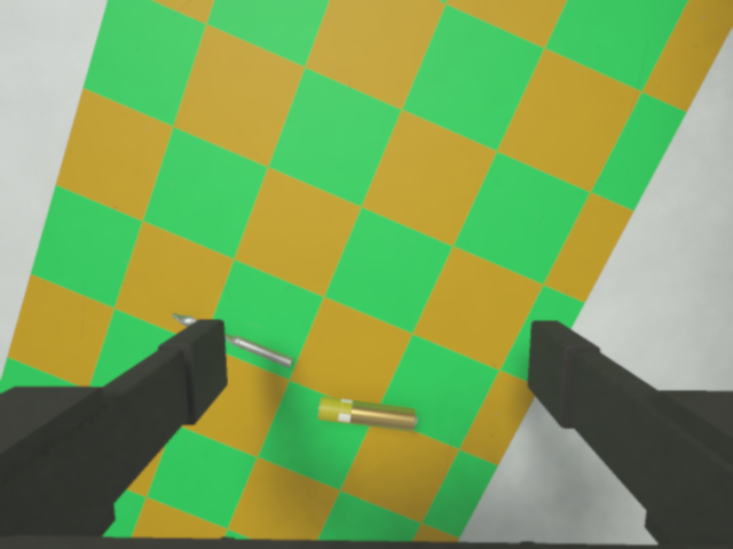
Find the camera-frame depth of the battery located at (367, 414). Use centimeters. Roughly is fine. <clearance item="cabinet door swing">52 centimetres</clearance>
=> 20 centimetres
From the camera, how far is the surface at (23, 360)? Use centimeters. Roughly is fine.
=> 21 centimetres
